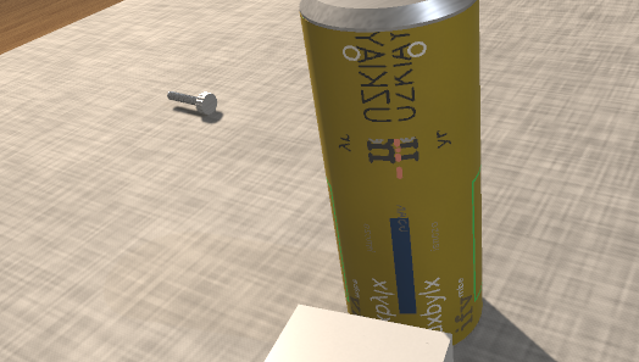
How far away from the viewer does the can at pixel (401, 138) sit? Approximately 18.8 centimeters
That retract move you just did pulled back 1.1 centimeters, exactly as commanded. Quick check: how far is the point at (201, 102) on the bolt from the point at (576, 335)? Approximately 27.4 centimeters
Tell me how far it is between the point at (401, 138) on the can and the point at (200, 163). Approximately 21.6 centimeters
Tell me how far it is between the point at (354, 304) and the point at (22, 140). Approximately 29.4 centimeters
